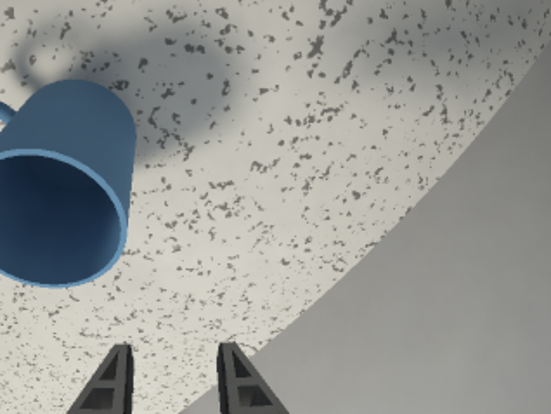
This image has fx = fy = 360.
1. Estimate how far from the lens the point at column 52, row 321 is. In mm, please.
314
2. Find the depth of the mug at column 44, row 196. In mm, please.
211
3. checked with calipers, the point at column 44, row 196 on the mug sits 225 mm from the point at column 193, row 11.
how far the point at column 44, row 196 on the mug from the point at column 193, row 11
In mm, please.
225
